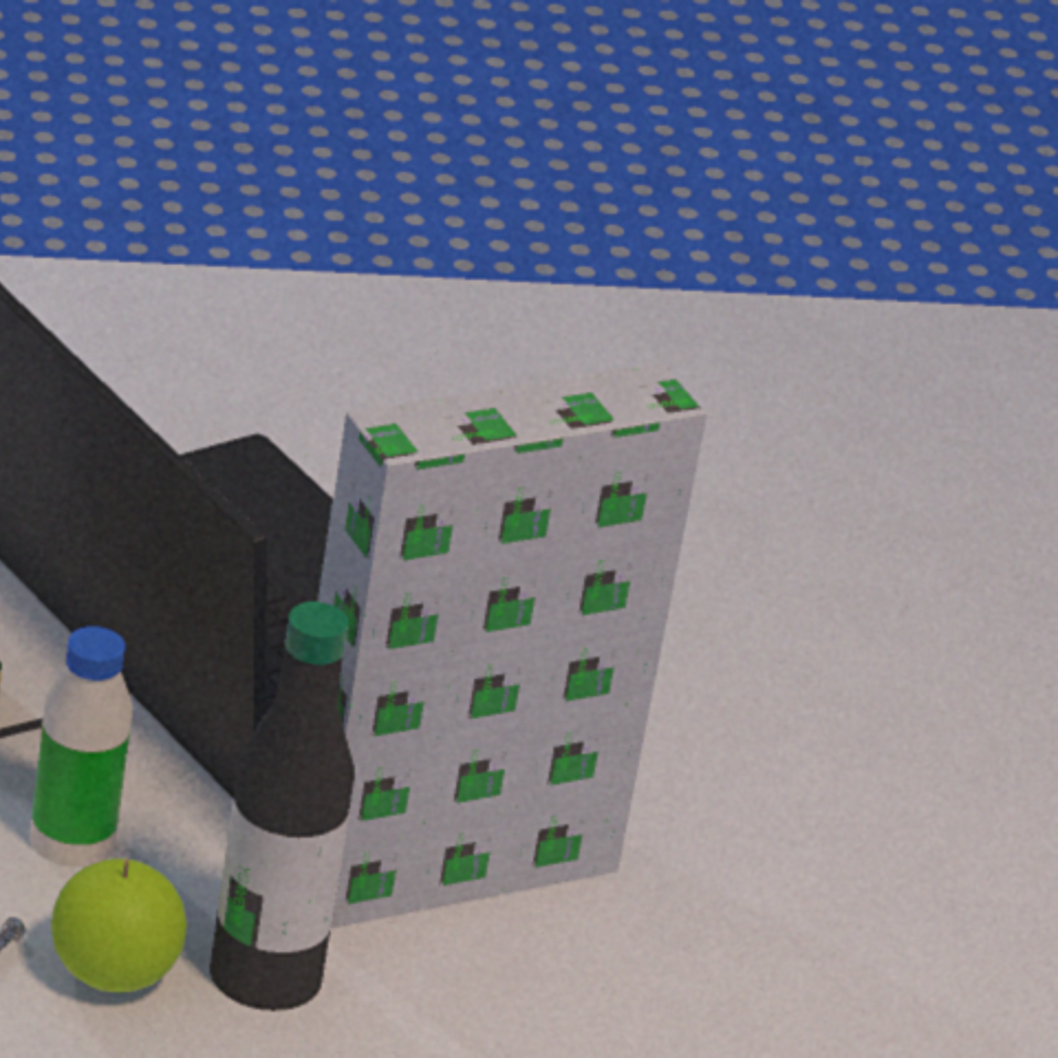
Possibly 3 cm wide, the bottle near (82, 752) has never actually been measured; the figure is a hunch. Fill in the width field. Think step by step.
Distance from the camera ≈ 286.0 cm
Edge pixels: (40, 741), (127, 752)
Apparent span = √((127 − 40)² + (752 − 741)²) = 88 px
Focal length ≈ 5400 px
Actual span = distance from the camera × apparent span / focal length = 286.0 × 88 / 5400 = 4.7 cm
